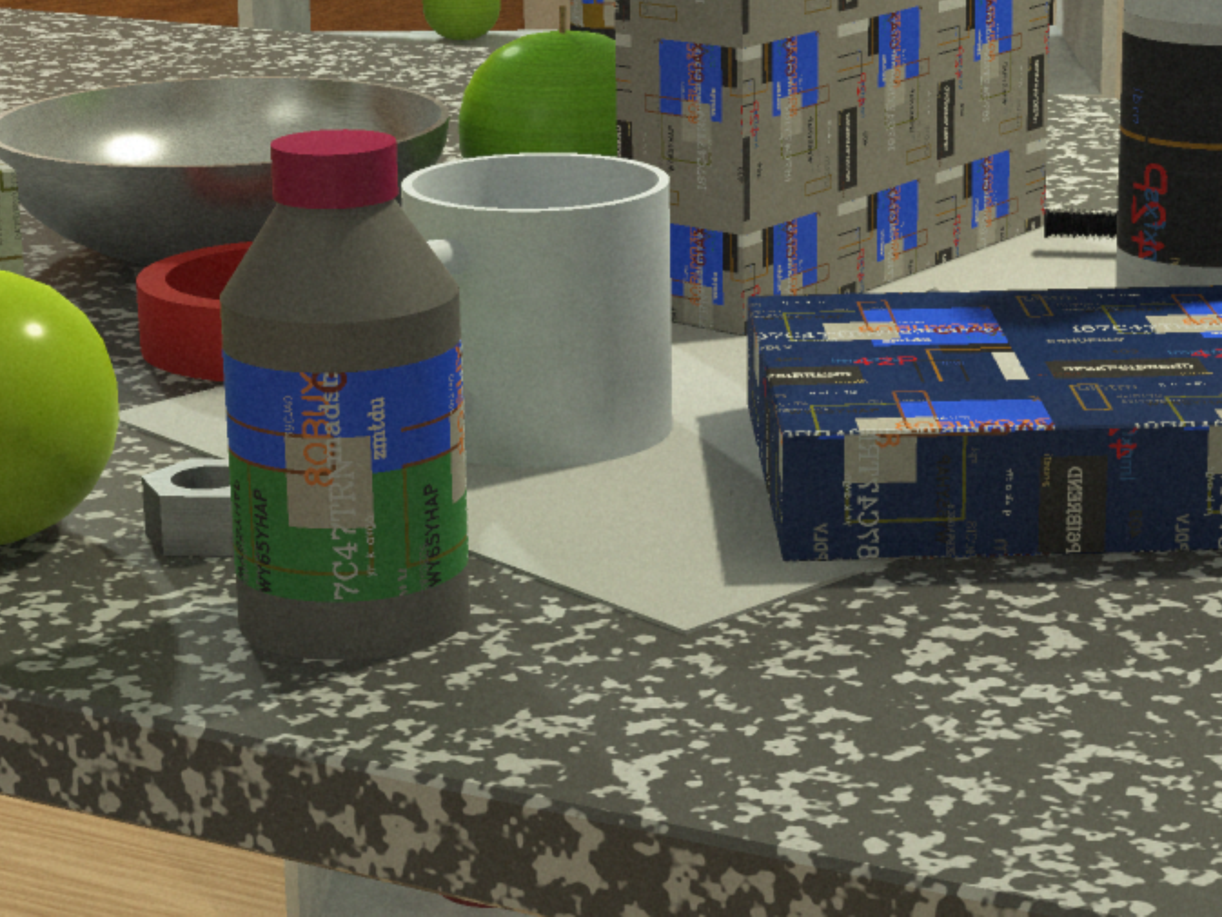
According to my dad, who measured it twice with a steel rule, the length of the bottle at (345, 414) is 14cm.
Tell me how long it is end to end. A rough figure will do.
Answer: It's 14cm.
